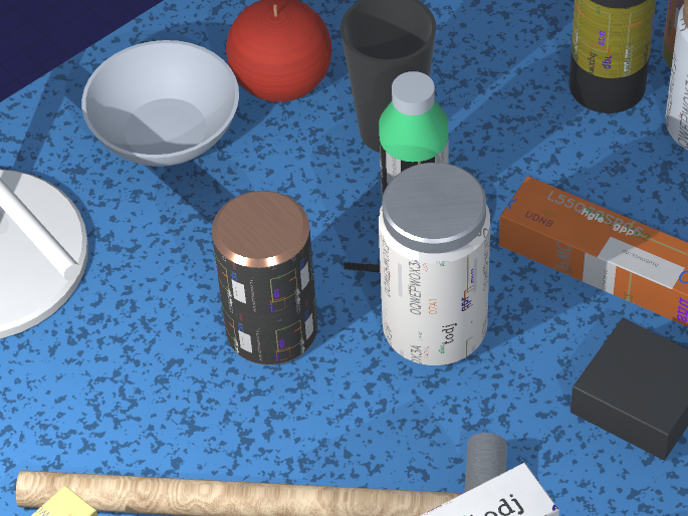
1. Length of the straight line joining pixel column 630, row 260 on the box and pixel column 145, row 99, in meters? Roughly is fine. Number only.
0.4
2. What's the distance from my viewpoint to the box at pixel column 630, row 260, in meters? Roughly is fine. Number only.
1.5
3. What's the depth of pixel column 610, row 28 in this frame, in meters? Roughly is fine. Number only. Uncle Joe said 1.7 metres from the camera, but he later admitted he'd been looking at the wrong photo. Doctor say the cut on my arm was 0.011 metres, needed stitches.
1.6
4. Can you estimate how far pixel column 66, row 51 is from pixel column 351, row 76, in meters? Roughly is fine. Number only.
1.3
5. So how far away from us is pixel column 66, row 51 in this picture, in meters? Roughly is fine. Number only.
2.8
